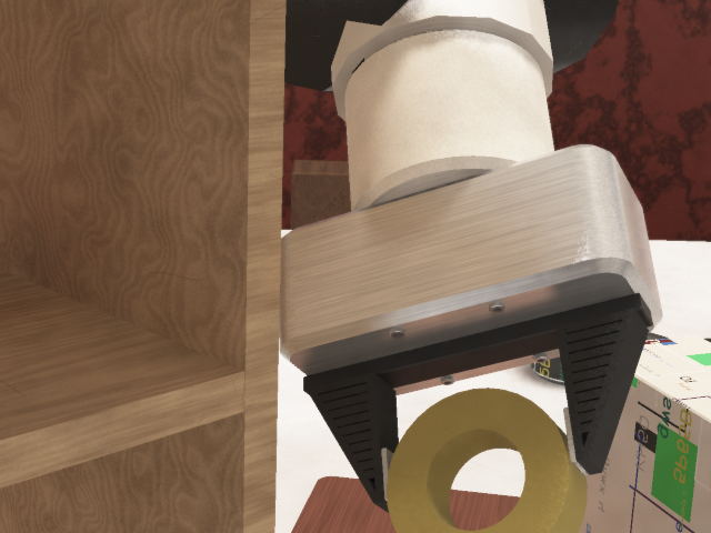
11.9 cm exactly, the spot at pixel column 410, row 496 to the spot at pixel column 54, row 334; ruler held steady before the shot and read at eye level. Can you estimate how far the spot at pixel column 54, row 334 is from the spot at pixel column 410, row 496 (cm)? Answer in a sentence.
From the spot at pixel column 410, row 496 to the spot at pixel column 54, row 334 it is 11.9 cm.

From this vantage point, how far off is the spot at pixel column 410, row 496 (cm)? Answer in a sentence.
The spot at pixel column 410, row 496 is at a depth of 39.7 cm.

